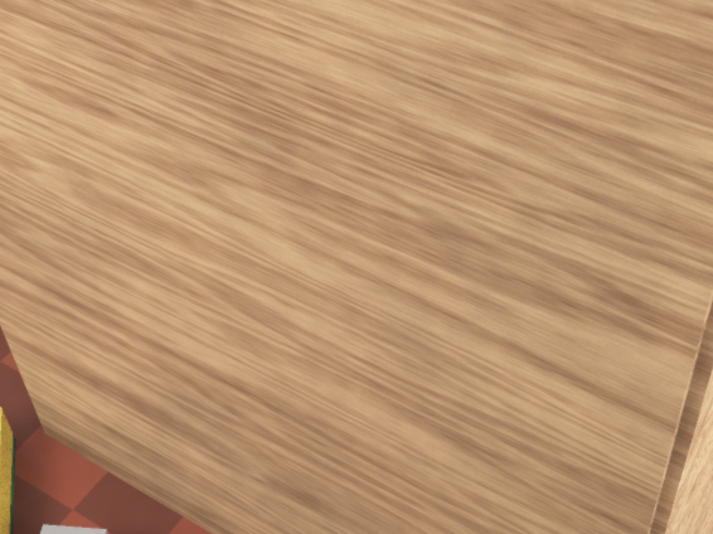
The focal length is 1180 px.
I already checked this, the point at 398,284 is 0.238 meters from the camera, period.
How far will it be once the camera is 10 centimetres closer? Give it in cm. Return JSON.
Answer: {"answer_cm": 13.8}
